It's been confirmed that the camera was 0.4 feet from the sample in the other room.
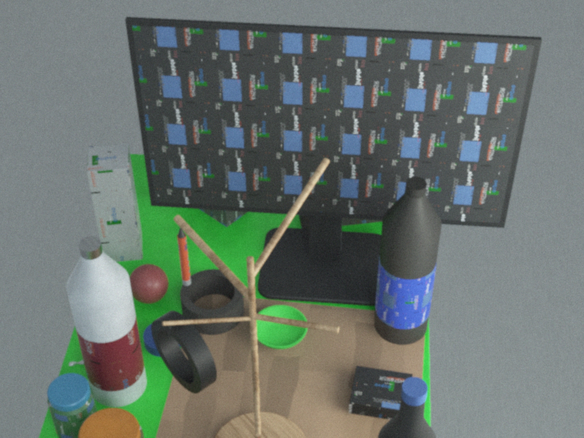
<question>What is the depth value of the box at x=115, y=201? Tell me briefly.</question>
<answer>The depth of the box at x=115, y=201 is 5.4 feet.</answer>
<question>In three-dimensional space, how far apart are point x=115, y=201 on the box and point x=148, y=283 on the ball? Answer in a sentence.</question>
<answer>The segment joining point x=115, y=201 on the box and point x=148, y=283 on the ball has a length of 0.5 feet.</answer>
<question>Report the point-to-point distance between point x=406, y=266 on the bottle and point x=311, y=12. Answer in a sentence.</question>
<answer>In the real scene, point x=406, y=266 on the bottle and point x=311, y=12 are separated by 7.7 feet, point to point.</answer>
